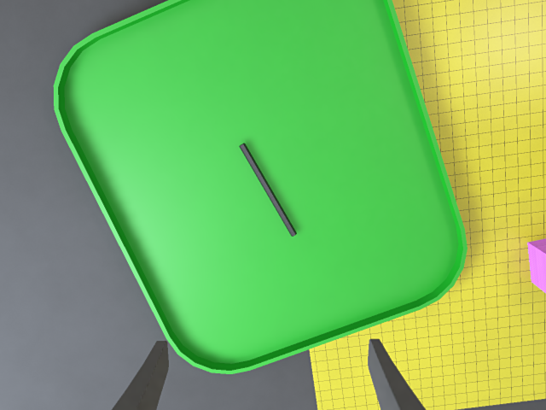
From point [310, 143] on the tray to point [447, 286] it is 6 inches.
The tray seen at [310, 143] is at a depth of 14 inches.
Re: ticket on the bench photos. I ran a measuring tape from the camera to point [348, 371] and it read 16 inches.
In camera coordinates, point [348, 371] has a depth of 16 inches.
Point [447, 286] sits 15 inches from the camera.
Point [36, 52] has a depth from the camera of 14 inches.
